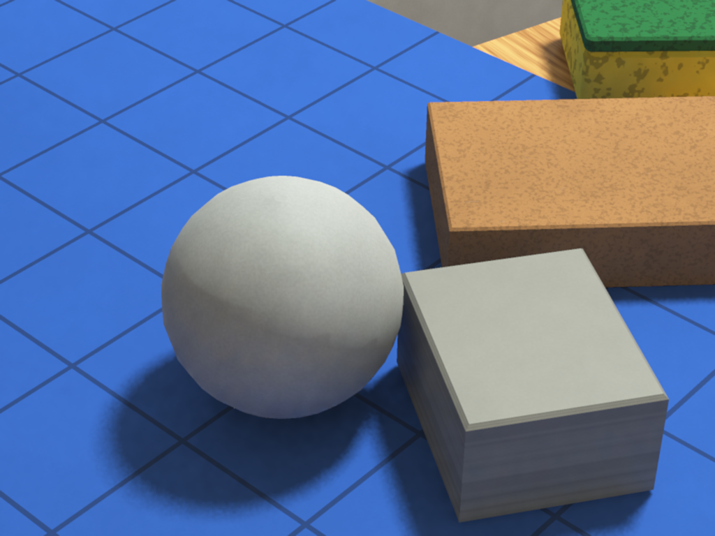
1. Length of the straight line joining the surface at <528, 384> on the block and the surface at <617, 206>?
0.101 m
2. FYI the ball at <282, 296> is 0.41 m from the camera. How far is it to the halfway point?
0.205 m
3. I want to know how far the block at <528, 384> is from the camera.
0.413 m
